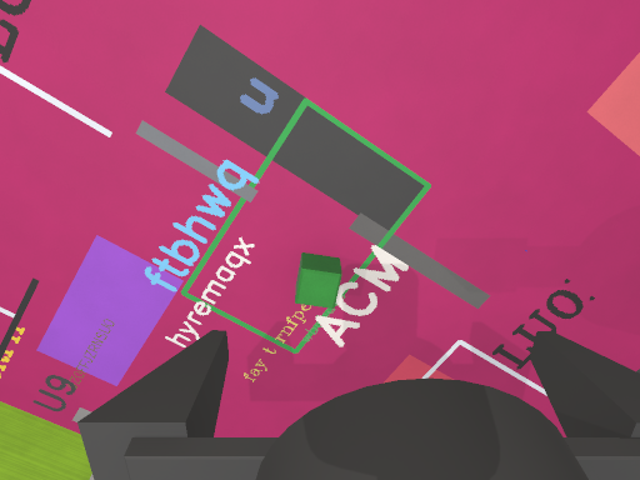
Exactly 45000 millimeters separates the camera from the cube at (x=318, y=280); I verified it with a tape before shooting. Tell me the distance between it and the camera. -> That 45000 millimeters doesn't fit this picture. I'd estimate 262 millimeters.
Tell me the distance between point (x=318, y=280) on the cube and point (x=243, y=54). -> 127 millimeters.
